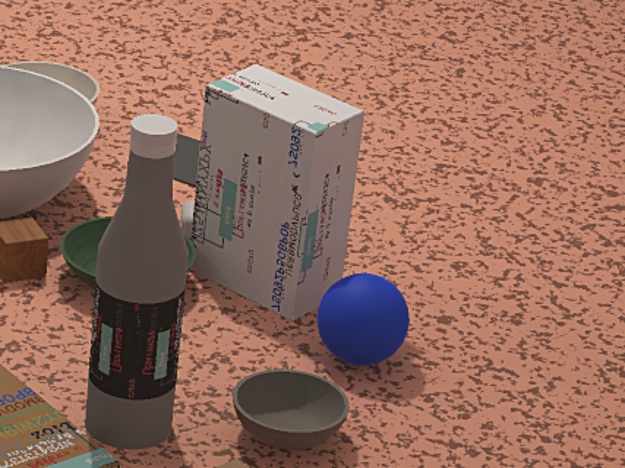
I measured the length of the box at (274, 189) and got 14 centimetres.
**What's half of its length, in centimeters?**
7

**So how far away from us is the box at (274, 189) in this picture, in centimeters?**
153

